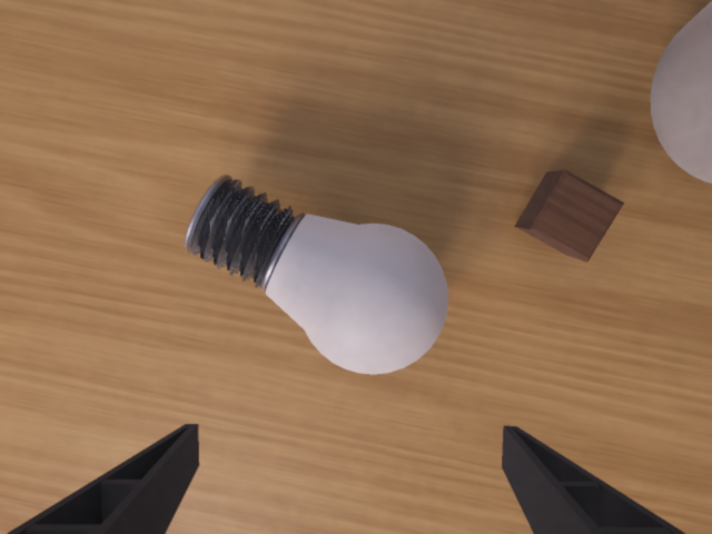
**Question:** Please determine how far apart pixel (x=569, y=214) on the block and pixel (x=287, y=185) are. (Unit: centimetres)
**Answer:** 8.6

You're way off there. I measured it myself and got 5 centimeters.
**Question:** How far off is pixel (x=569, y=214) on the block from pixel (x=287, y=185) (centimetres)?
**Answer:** 5

